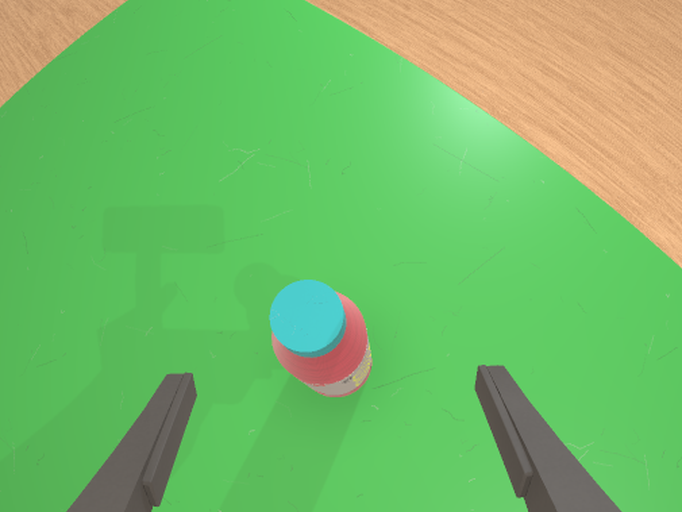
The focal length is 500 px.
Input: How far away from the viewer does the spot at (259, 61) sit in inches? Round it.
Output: 16
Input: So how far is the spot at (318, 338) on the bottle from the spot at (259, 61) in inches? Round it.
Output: 12
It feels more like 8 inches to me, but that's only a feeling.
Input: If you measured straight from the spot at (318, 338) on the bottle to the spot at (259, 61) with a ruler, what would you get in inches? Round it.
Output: 12
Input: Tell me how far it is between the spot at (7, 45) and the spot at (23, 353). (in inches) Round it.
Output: 86
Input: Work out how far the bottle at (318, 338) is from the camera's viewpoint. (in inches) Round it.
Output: 8
